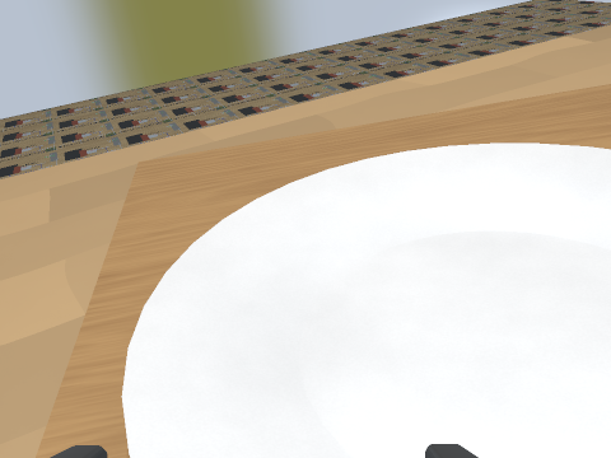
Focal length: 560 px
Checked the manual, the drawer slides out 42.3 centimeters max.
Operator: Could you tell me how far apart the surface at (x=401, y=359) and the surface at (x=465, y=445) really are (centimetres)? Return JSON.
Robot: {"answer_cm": 3.7}
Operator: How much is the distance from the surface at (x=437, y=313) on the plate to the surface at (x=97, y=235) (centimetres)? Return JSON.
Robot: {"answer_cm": 18.5}
